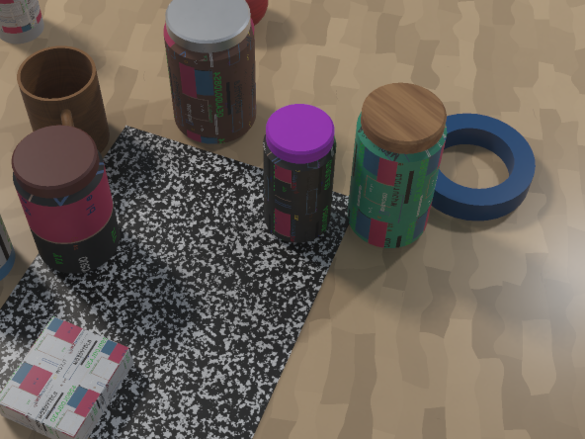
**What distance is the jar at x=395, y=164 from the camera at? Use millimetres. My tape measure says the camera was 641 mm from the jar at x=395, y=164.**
641 mm.

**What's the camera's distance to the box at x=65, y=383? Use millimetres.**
628 mm.

